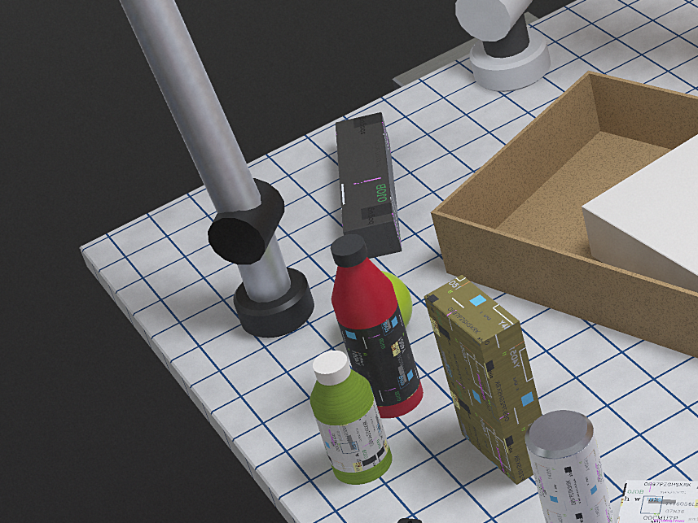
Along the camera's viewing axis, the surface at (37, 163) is 411 cm out.
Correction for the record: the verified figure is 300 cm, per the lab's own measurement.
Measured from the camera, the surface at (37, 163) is 300 cm away.
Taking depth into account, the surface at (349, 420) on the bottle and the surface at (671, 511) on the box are 21 cm apart.
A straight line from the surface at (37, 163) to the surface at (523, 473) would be 194 cm long.
